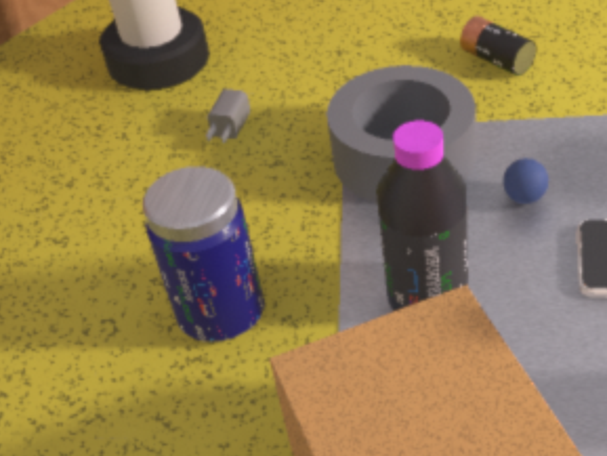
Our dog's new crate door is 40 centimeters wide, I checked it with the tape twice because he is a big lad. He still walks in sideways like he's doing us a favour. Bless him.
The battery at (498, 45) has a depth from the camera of 86 centimeters.
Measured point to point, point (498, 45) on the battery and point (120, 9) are 32 centimeters apart.
